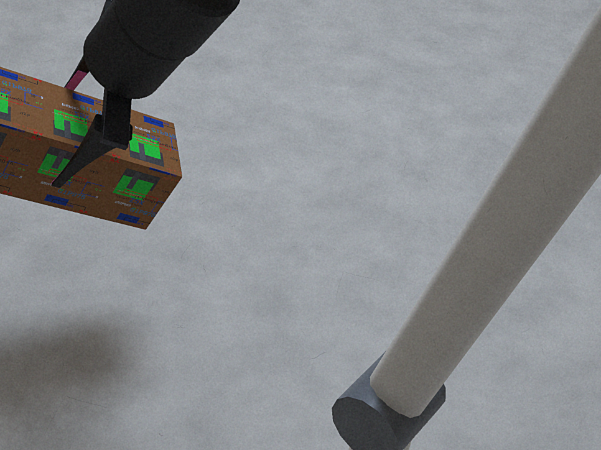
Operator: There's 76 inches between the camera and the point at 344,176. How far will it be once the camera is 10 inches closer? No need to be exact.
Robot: 66 inches.
